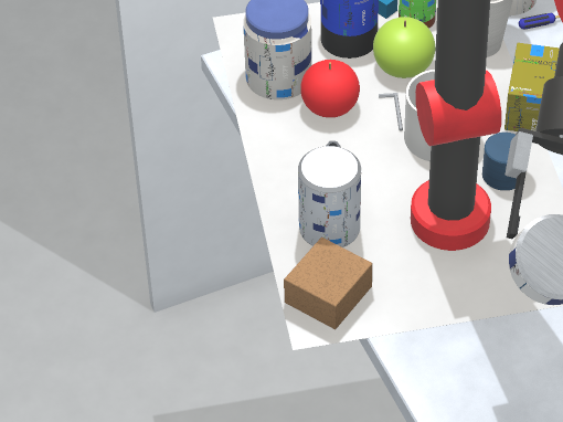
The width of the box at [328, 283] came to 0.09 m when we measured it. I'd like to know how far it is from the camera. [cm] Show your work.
Physical size: about 9.0 cm (given)
Edge pixels: (296, 265), (360, 300)
Size in pixels = sqrt((360 - 296)^2 + (300 - 265)^2) = 73 px
Focal length: about 1820 px
Distance from the camera = focal length * physical size / size in pixels = 1820 * 9.0 / 73 = 224.4 cm
